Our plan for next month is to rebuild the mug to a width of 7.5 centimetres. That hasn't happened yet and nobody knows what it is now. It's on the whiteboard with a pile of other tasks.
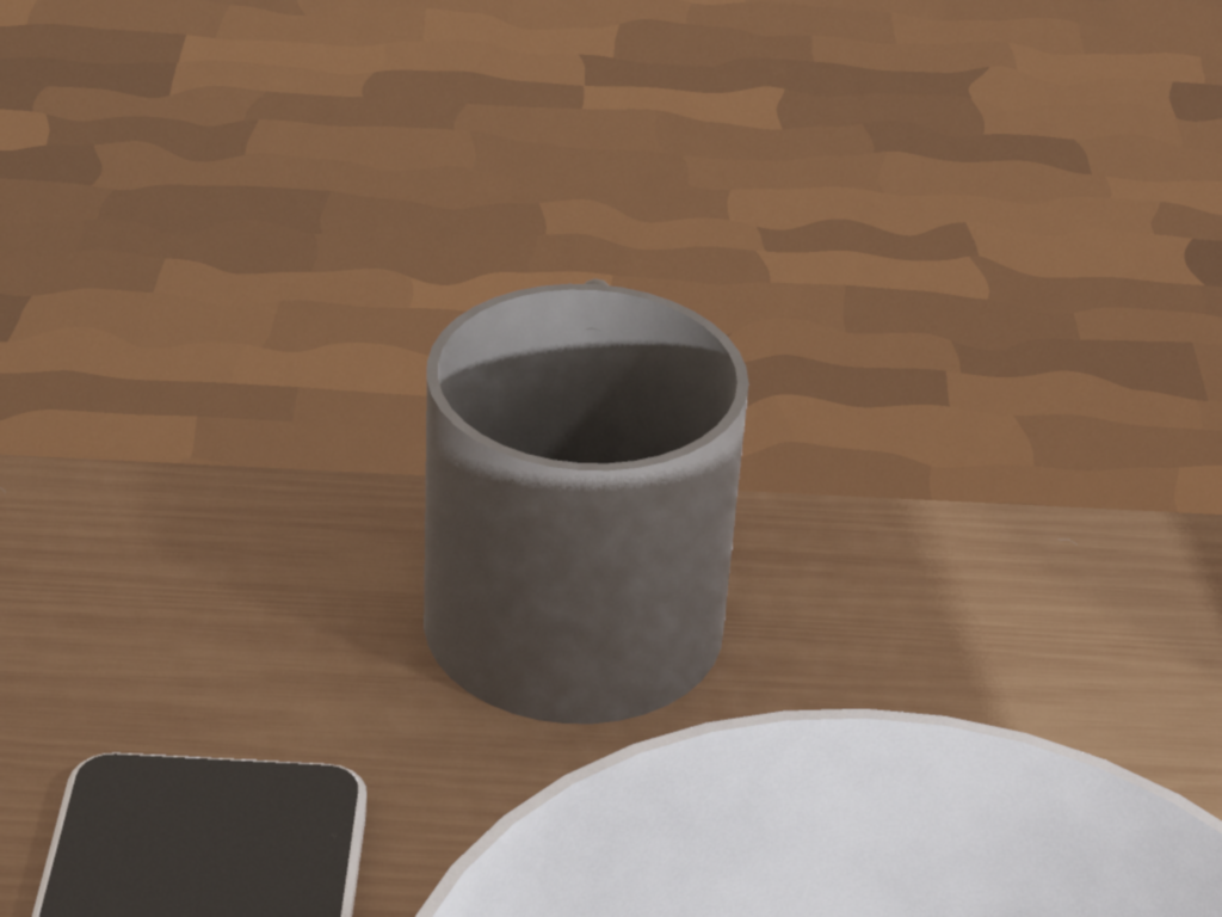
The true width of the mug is 8.4 centimetres.
